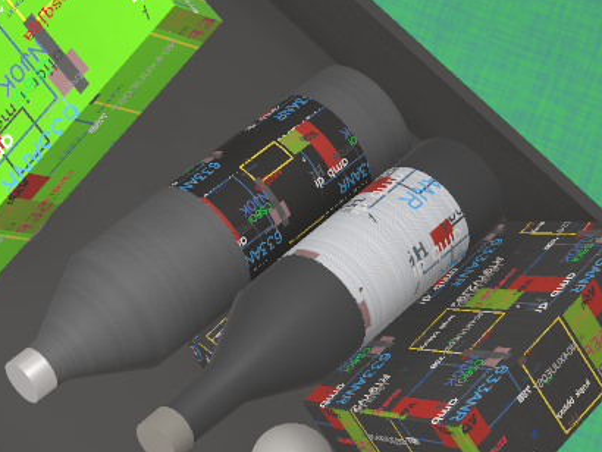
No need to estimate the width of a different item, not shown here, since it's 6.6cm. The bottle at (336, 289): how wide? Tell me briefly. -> Approximately 7cm.
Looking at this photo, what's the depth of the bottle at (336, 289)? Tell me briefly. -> It's 124cm away.
